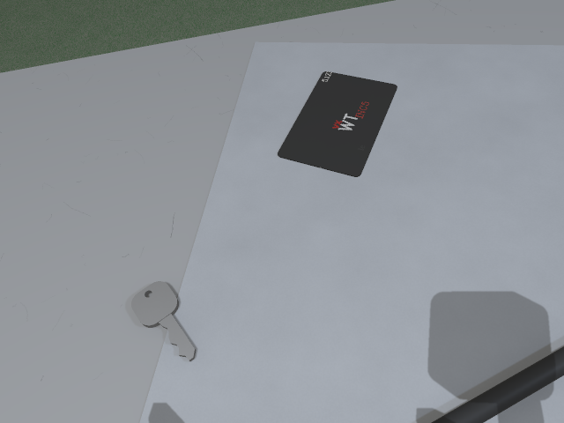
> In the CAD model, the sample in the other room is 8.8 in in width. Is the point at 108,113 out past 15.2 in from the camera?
No
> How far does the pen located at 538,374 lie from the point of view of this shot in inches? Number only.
7.5
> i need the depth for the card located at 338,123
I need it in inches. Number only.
11.7
